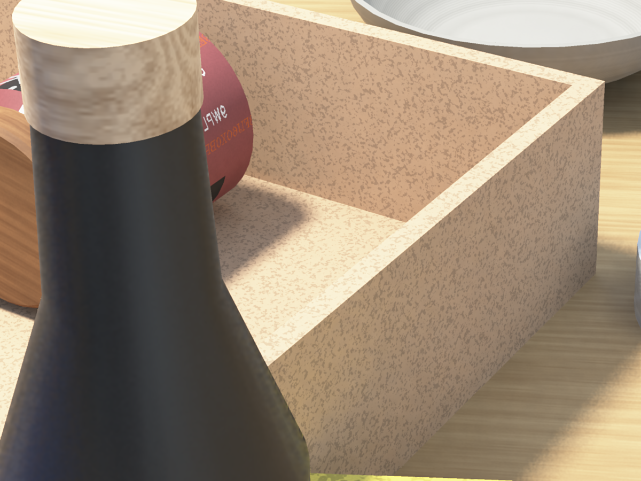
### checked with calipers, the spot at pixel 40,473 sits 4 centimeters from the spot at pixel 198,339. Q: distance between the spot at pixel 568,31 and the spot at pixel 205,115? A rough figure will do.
25 centimeters

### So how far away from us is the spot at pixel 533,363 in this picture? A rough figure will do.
67 centimeters

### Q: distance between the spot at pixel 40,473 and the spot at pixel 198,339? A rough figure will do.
4 centimeters

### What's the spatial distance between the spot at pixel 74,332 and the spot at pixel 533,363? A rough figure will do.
34 centimeters

